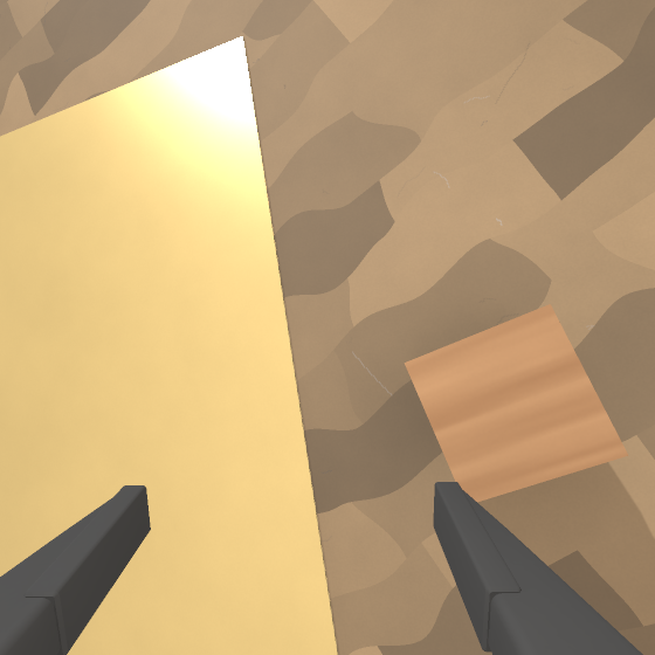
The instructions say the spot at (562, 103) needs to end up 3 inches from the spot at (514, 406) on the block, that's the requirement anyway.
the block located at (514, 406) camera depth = 4 inches
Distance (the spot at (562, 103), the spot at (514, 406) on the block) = 5 inches
